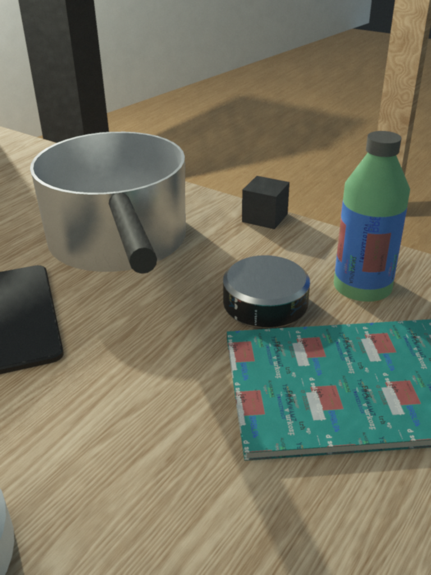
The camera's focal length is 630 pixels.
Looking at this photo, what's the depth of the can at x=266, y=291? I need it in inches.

roughly 23.3 inches

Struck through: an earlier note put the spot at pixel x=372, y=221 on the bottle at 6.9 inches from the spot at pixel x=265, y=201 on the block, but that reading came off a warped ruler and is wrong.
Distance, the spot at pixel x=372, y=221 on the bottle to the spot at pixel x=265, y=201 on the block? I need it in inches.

roughly 7.3 inches

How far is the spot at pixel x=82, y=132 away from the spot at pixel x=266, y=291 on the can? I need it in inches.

roughly 81.2 inches

